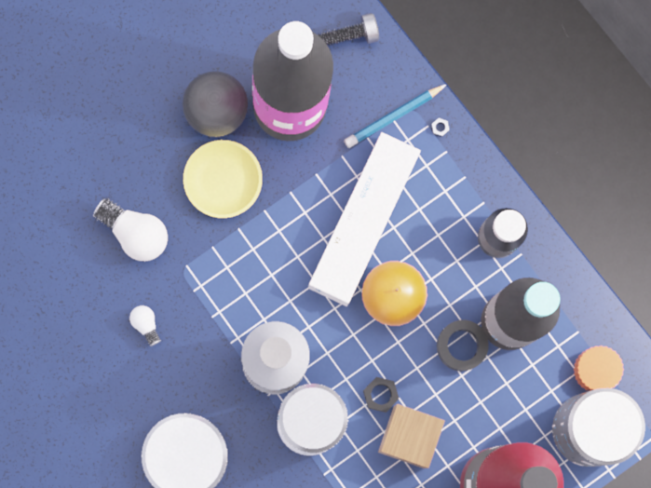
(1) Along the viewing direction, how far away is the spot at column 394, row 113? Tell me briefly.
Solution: Close to 6.7 feet.
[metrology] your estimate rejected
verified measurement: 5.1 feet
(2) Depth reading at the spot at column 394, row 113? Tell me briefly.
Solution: Using the given value, 5.1 feet.
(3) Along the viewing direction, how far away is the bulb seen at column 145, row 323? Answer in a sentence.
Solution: The depth is 5 feet.
